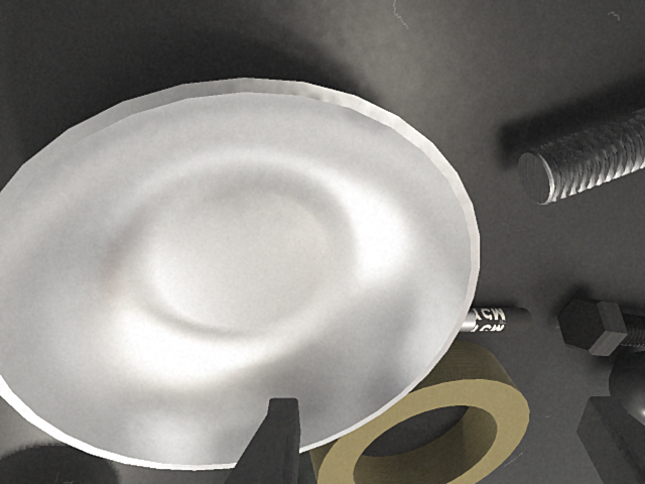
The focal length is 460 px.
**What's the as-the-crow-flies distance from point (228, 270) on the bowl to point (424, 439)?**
My estimate is 17.4cm.

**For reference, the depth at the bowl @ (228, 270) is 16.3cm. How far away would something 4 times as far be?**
Going by the figure you gave, it's 65.2cm.

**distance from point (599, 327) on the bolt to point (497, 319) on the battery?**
It comes to 4.7cm.

